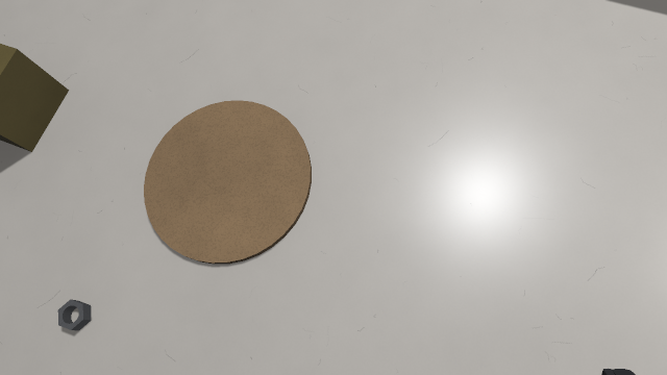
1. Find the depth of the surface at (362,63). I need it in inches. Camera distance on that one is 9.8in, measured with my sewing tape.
It's 9.8in.
